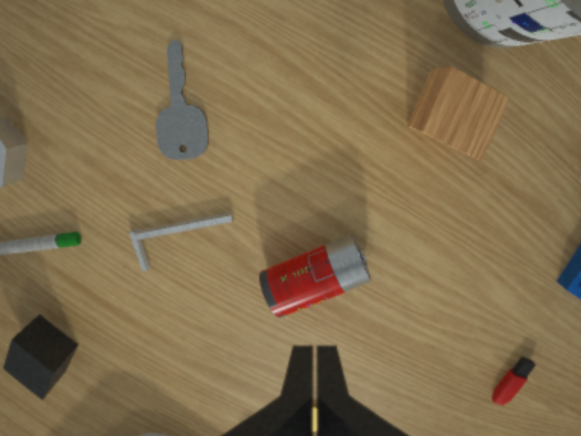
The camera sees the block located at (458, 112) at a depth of 15.9 cm.
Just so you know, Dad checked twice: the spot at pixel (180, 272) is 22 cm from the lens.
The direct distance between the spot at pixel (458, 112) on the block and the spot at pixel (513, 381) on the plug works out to 17.7 cm.
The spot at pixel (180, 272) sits 22 cm from the camera.
